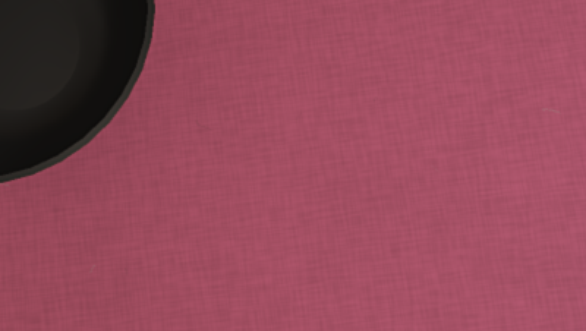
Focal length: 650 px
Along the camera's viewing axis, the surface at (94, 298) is 28.1 cm out.
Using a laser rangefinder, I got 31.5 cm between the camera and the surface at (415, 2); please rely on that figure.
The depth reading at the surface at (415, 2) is 31.5 cm.
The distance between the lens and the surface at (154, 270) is 28.5 cm.
